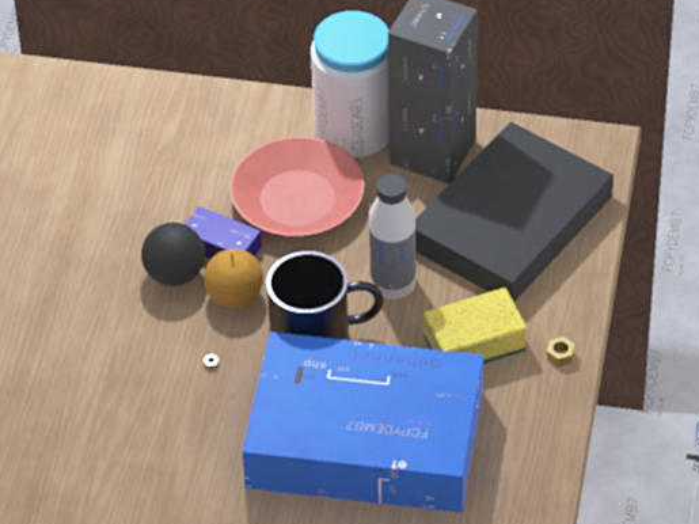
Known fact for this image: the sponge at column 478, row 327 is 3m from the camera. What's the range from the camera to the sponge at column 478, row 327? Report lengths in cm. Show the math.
Distance from the camera = 300.0 cm (given)
So the depth is 300.0 cm.
